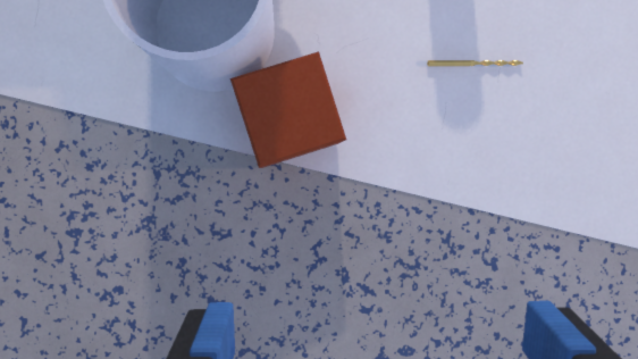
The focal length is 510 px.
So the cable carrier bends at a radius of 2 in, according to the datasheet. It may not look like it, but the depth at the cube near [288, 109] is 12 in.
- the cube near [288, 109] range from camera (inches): 12
